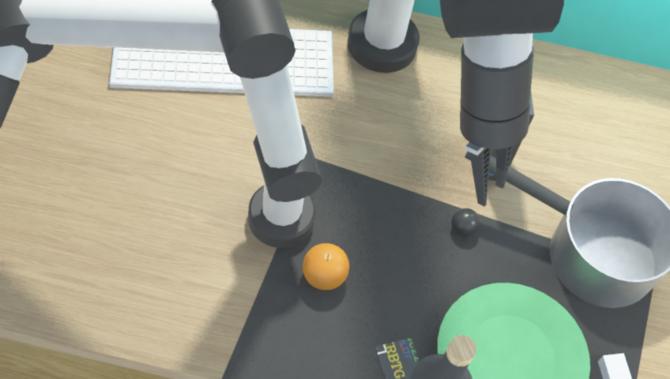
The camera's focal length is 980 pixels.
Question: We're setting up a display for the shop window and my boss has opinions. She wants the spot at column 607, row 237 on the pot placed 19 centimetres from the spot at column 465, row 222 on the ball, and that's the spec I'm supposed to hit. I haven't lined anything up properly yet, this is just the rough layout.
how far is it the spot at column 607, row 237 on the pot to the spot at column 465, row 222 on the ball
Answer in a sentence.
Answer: The 3D distance between the spot at column 607, row 237 on the pot and the spot at column 465, row 222 on the ball comes to 23 centimetres.

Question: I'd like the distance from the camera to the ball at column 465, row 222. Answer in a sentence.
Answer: Measured from the camera, the ball at column 465, row 222 is 146 centimetres away.

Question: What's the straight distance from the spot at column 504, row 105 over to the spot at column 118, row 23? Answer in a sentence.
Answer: A string stretched from the spot at column 504, row 105 to the spot at column 118, row 23 would measure 45 centimetres.

